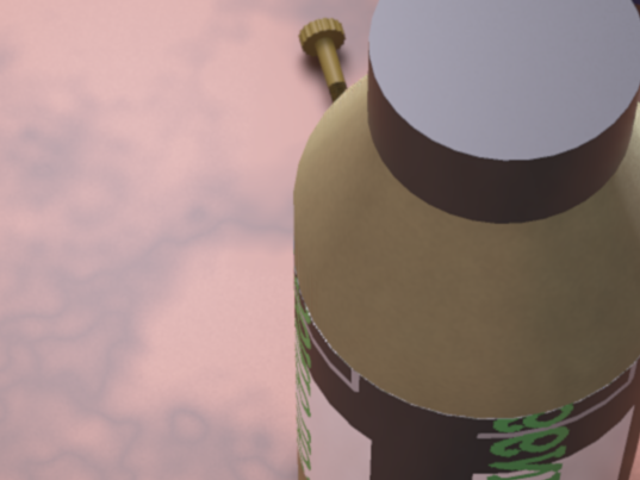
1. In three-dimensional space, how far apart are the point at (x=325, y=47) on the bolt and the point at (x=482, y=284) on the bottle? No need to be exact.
Somewhere around 12 centimeters.
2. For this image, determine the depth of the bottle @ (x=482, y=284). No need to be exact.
Roughly 29 centimeters.
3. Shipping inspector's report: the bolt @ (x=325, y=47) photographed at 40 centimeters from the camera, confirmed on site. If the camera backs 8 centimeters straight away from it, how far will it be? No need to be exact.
That comes to 48 centimeters.
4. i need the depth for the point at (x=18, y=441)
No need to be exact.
Depth: 37 centimeters.
